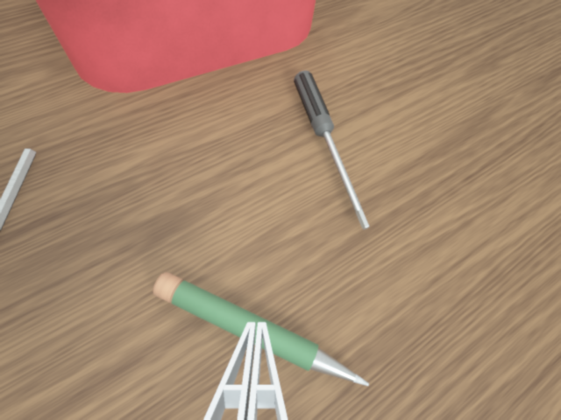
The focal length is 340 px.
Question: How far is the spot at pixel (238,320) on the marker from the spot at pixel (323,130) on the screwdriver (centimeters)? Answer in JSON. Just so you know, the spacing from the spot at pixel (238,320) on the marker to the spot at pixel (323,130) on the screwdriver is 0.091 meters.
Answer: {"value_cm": 9.1}

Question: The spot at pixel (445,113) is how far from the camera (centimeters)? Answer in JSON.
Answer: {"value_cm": 17.5}

